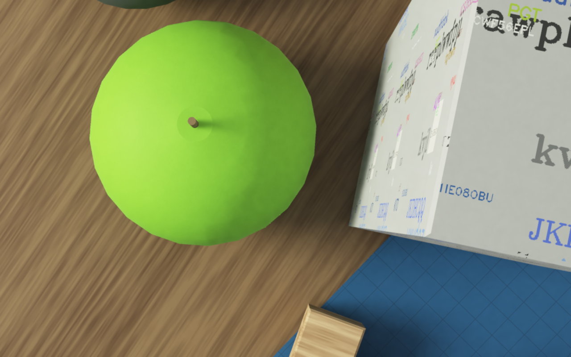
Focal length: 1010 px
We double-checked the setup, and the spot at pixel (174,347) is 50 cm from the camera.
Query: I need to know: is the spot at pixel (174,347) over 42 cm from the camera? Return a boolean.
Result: True
